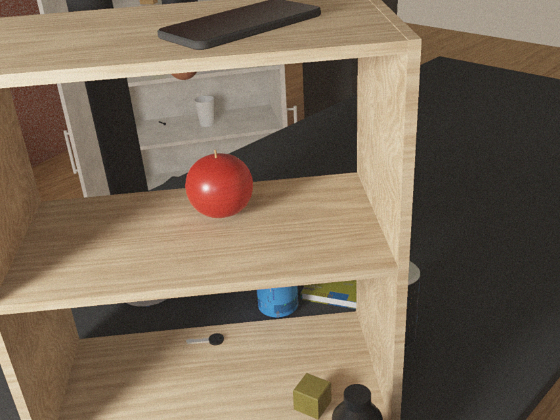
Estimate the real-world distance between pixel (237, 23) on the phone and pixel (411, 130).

~19 cm

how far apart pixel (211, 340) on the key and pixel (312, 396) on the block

~21 cm

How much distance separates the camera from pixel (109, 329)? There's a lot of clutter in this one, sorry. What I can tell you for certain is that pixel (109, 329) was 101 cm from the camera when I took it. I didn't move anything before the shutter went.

101 cm

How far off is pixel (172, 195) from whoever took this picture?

~85 cm

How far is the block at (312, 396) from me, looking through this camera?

~81 cm

